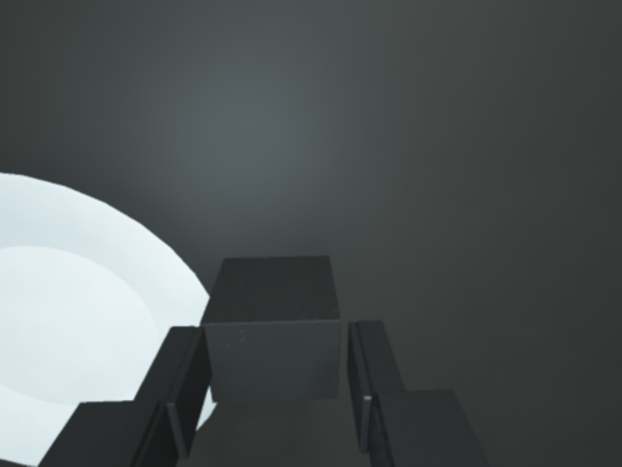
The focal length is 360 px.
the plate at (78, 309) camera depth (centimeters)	23.5
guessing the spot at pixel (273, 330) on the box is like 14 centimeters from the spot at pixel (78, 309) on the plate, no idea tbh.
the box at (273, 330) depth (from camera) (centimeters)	17.1
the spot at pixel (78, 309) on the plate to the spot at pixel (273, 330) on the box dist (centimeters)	14.9
